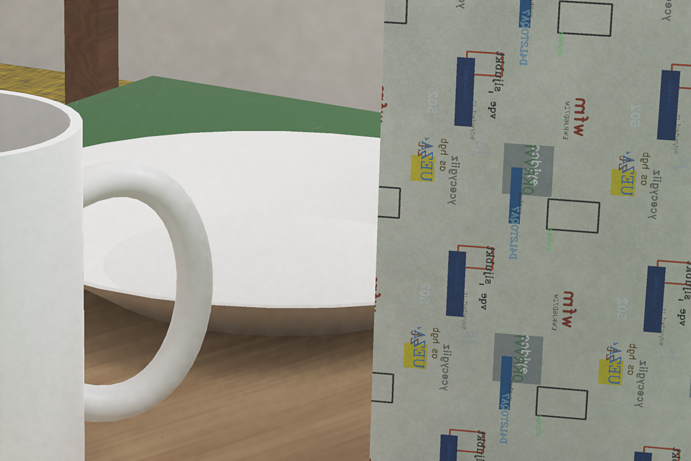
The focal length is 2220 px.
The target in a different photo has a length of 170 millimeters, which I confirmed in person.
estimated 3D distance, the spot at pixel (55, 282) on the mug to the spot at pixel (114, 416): 58 millimeters
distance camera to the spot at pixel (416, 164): 568 millimeters
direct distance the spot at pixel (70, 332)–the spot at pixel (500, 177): 117 millimeters
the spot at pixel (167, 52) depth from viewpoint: 4435 millimeters
